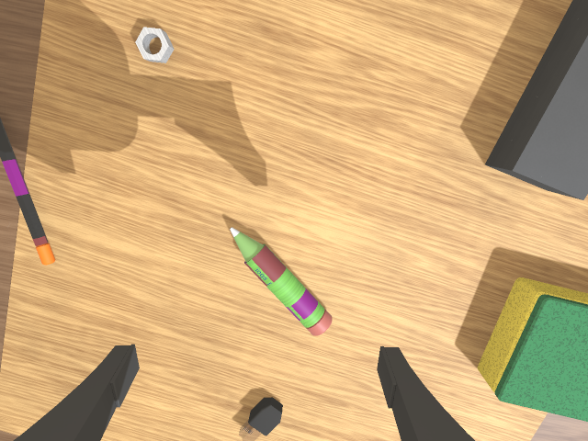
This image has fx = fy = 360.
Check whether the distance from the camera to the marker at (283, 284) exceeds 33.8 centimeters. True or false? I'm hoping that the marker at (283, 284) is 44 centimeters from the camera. False.
